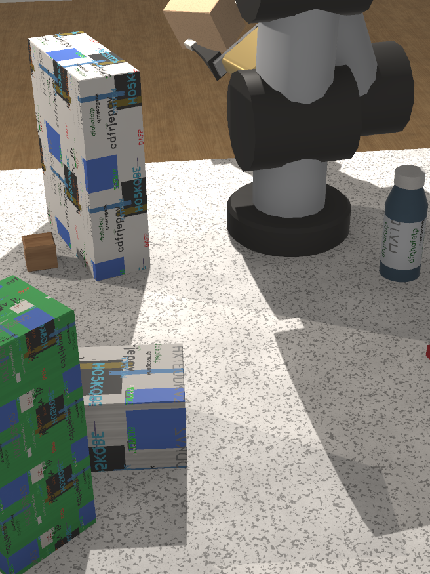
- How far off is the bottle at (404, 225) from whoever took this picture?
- 0.9 m.
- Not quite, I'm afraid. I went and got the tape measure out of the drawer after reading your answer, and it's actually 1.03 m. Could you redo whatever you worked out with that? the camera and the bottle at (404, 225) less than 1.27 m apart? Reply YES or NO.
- YES.
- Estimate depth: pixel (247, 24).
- 5.13 m.
